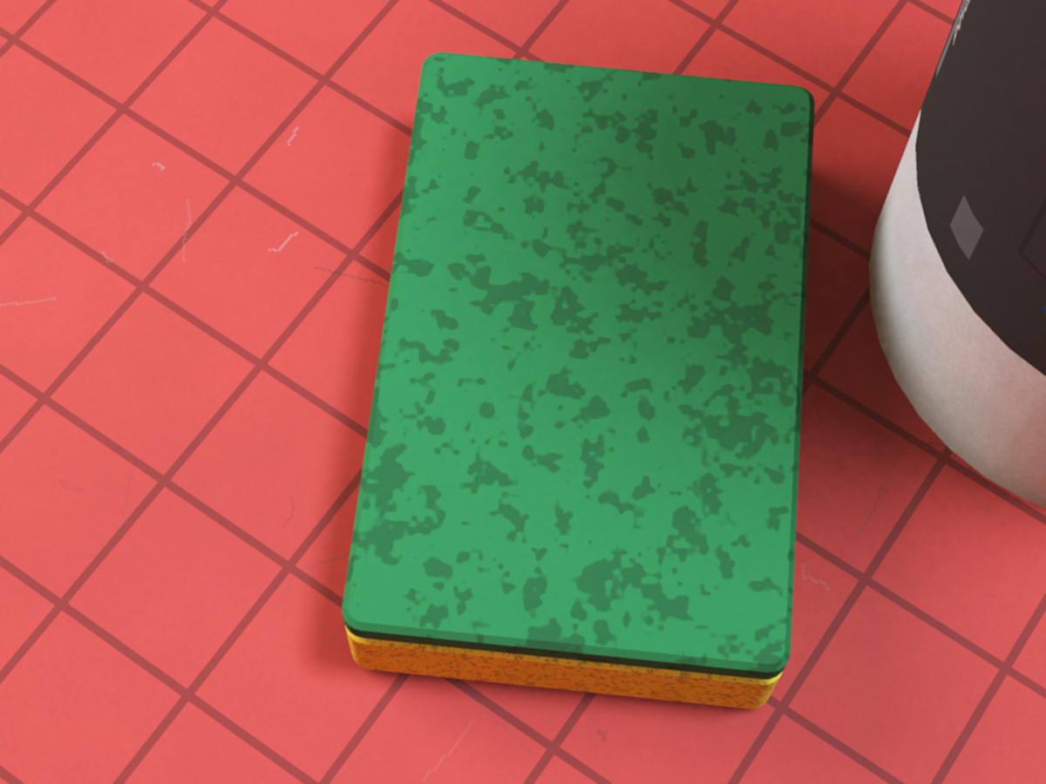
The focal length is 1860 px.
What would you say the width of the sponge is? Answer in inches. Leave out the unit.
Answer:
2.6
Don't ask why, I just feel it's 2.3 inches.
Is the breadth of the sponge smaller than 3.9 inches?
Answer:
Yes
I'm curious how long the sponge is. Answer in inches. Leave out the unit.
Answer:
4.2
